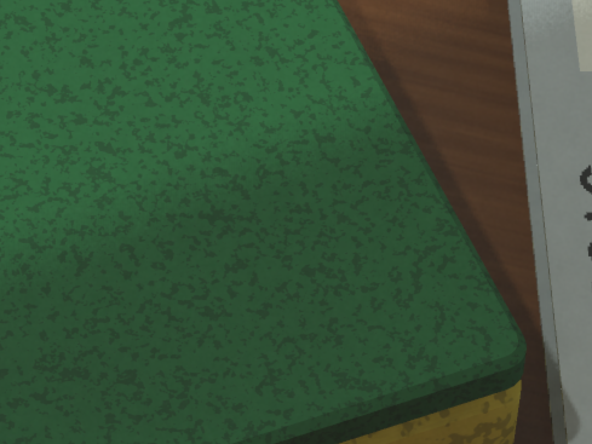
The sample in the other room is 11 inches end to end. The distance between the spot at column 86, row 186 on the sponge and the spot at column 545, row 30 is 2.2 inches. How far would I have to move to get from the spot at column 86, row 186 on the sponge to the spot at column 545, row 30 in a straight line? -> 2.2 inches.
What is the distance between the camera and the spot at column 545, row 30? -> 18 inches.
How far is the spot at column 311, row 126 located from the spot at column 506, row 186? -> 1.3 inches.
